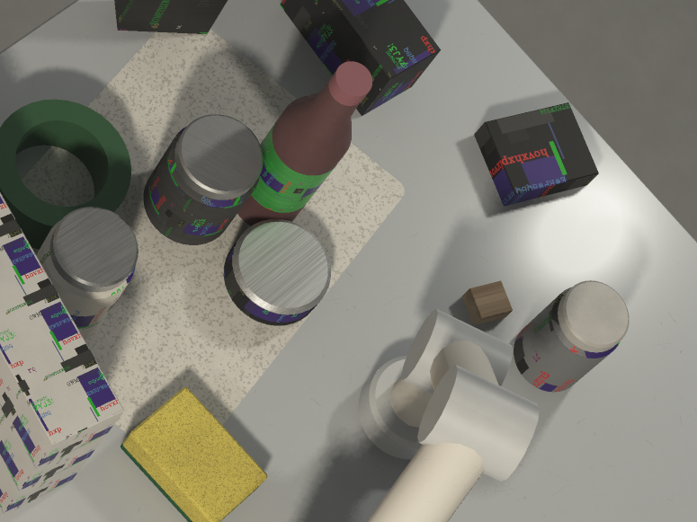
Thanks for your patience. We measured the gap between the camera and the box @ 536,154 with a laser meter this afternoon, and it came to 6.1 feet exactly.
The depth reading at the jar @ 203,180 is 5.5 feet.
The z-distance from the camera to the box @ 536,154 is 6.1 feet.
